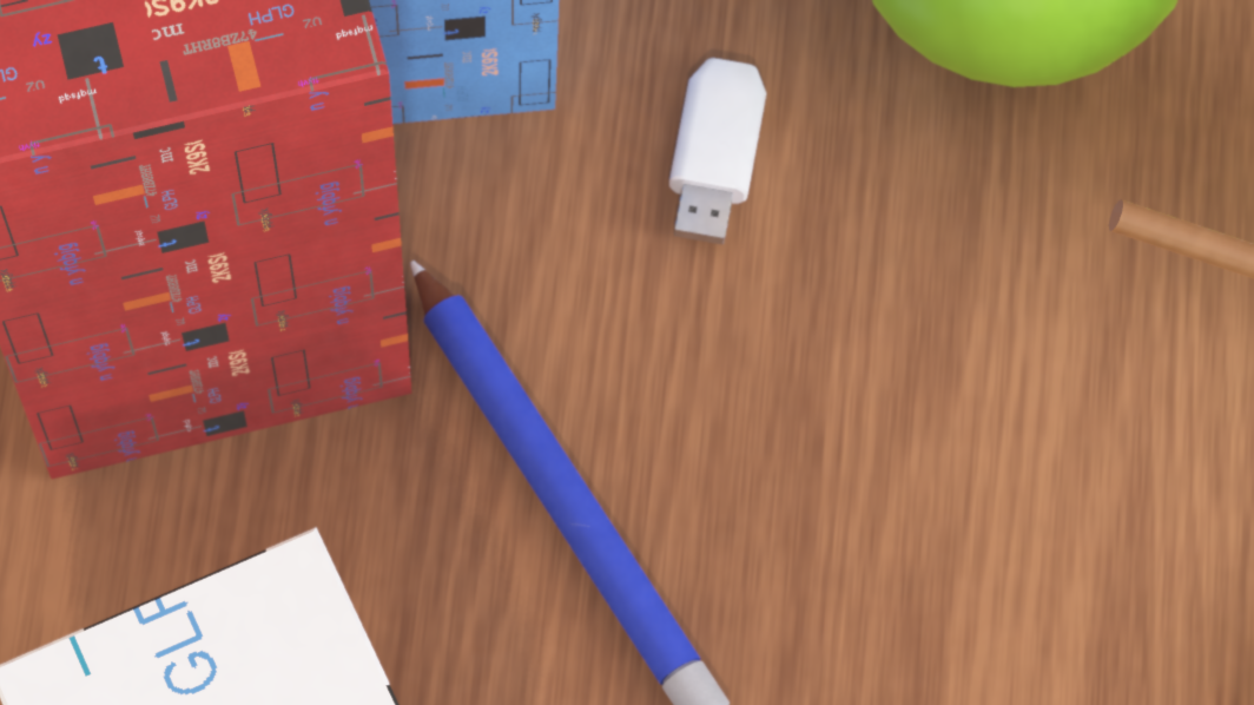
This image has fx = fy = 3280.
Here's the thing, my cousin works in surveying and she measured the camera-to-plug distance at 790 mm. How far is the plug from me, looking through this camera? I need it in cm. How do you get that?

Depth = 79.0 cm (given)
Answer: 79.0 cm
